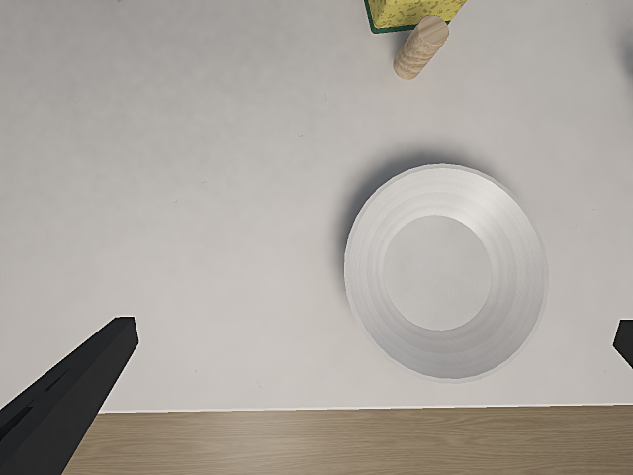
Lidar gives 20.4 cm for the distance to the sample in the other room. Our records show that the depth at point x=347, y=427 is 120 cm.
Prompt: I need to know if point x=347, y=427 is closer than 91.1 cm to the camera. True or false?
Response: false

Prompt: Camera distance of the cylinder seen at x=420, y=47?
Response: 27.3 cm

